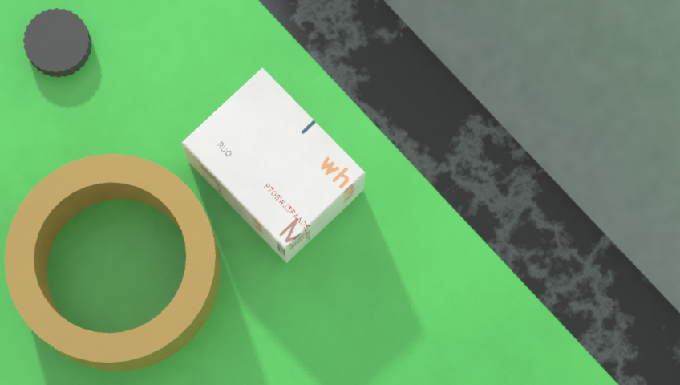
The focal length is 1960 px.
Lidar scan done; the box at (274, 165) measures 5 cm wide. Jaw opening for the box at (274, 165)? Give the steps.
Actual size ≈ 5.0 cm (given)
So the width is 5.0 cm.
